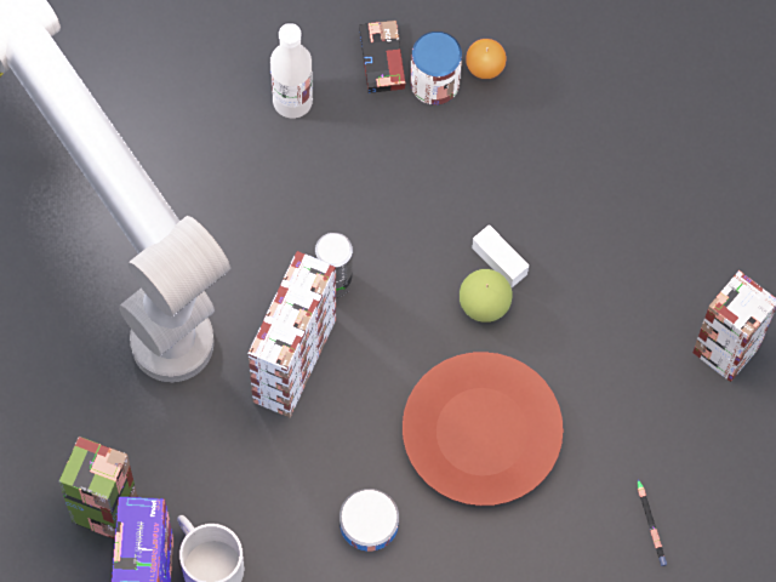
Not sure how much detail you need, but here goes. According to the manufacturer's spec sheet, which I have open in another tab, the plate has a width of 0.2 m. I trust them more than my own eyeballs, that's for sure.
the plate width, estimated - 0.2 m
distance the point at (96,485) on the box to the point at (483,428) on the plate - 0.5 m
